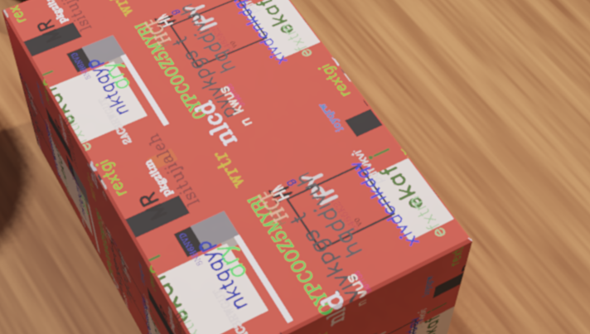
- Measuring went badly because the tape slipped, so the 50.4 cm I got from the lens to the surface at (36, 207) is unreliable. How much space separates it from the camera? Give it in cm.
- 39.9 centimetres
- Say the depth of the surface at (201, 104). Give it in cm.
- 33.8 centimetres
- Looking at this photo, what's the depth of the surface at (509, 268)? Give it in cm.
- 39 centimetres
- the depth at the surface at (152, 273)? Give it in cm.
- 30.8 centimetres
